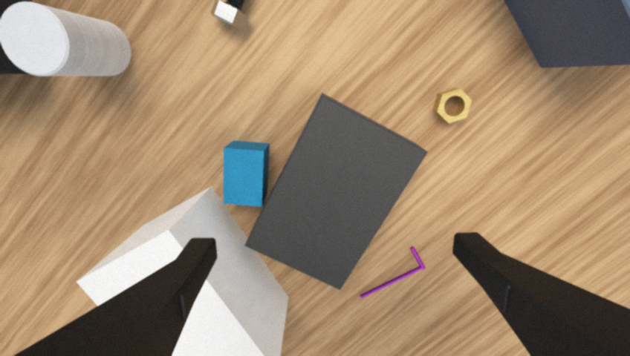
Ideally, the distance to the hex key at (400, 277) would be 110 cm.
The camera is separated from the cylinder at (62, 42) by 16.2 cm.
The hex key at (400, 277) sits 26 cm from the camera.
